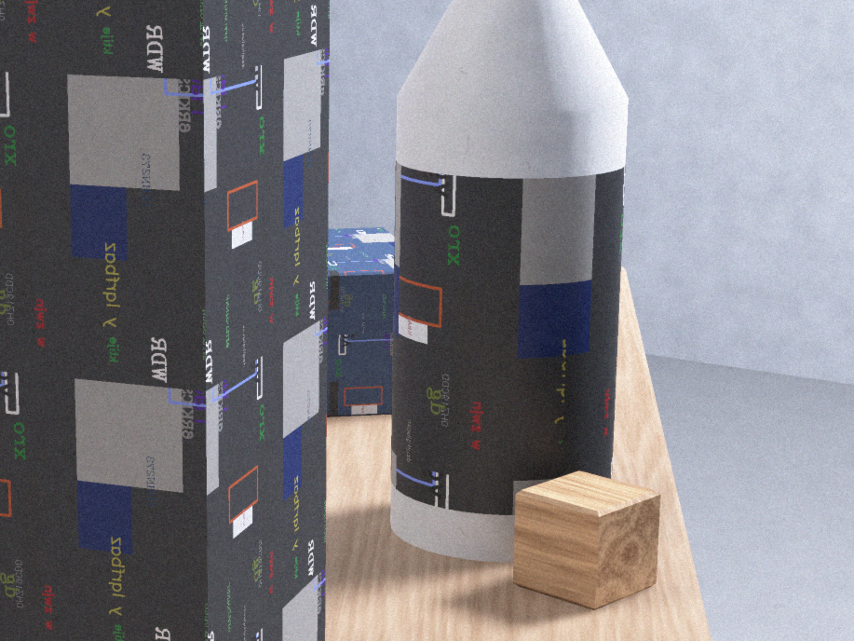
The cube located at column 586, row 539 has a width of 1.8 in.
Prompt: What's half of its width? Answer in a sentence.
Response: Going by the figure you gave, it's 0.9 in.

